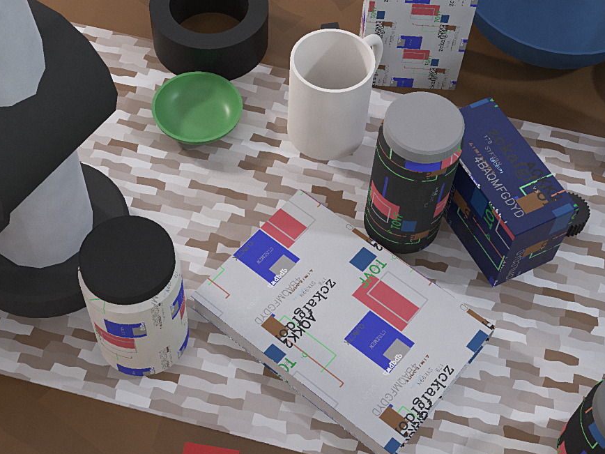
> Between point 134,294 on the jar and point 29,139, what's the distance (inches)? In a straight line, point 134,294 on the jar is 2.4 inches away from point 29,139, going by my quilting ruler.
2.4
